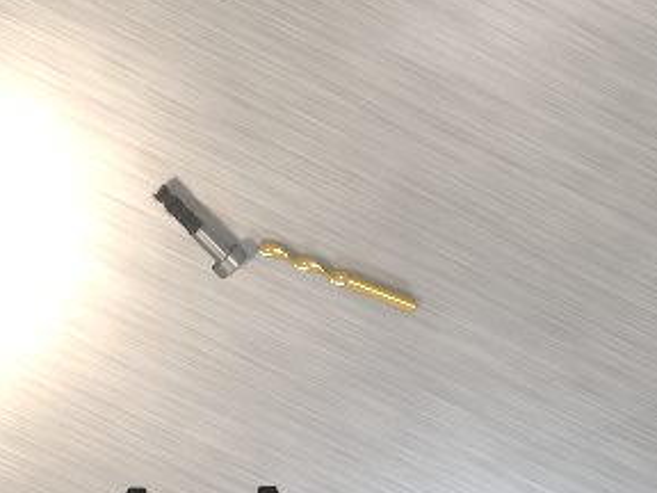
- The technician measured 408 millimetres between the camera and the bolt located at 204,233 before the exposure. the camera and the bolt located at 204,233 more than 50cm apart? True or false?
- False.
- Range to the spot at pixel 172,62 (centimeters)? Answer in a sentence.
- The camera is 40.3cm from the spot at pixel 172,62.
